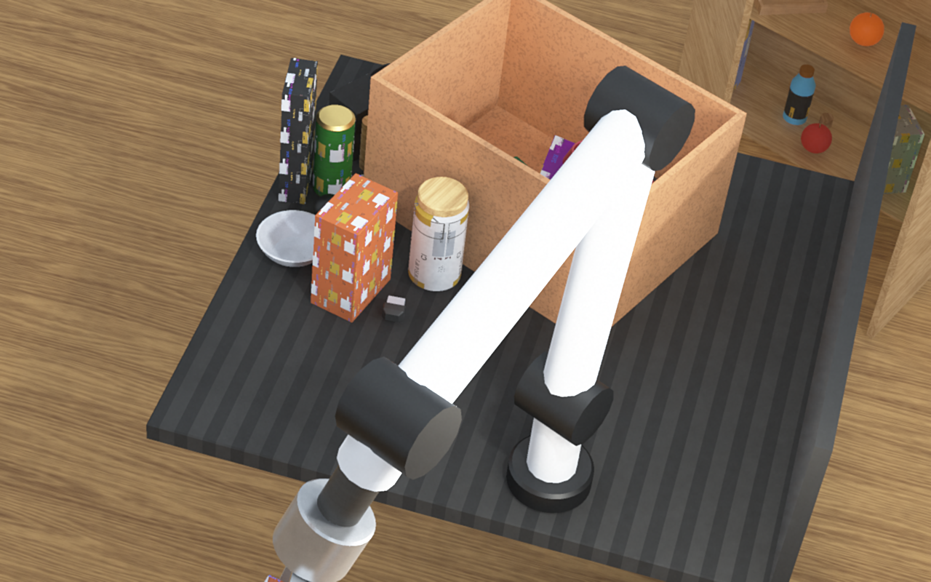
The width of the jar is 0.07 m.
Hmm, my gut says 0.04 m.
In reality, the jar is 0.07 m wide.
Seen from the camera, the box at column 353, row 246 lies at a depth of 2.6 m.
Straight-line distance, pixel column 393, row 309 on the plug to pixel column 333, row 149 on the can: 0.25 m.
